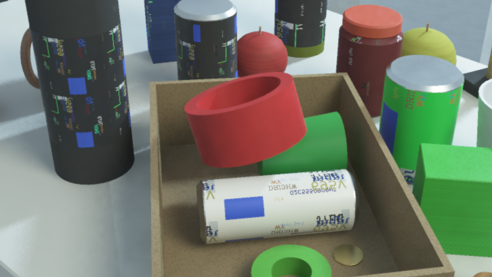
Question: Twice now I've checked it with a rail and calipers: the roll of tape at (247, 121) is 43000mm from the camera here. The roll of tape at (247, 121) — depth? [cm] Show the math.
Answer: 43000mm can't be right, so I'll go by the picture.
Actual size ≈ 9.3 cm
Opposite edges: (194, 136), (299, 104)
Size in pixels = sqrt((299 - 194)^2 + (136 - 104)^2) = 110 px
Focal length ≈ 680 px
Depth = focal length * actual size / size in pixels = 680 * 9.3 / 110 = 57.5 cm
